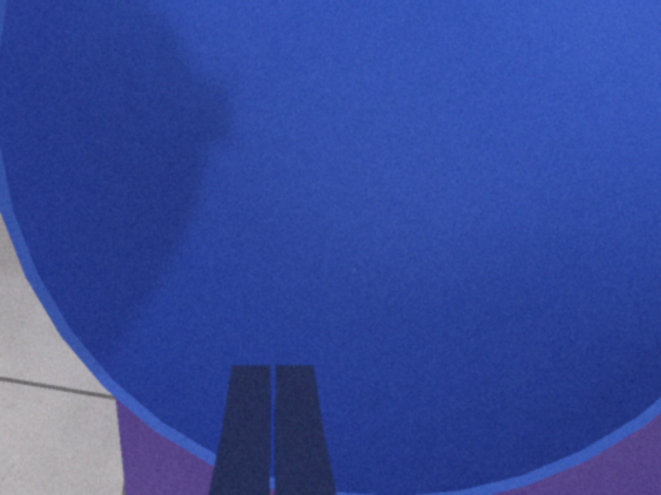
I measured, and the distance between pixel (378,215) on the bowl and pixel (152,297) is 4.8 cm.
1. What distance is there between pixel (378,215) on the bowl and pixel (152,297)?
4.8 cm
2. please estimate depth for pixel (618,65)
About 13.1 cm
